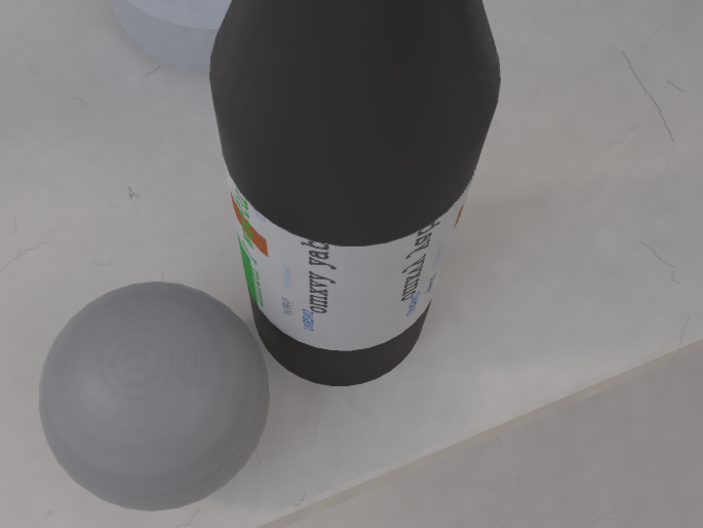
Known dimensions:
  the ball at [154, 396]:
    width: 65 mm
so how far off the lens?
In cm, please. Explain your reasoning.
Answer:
True span = 6.5 cm, as given
Endpoints: (39, 396), (269, 396)
Span in pixels = 269 − 39 = 230 px
Focal length ≈ 920 px
Distance from the camera = focal length × true span / span in pixels = 920 × 6.5 / 230 = 26.0 cm
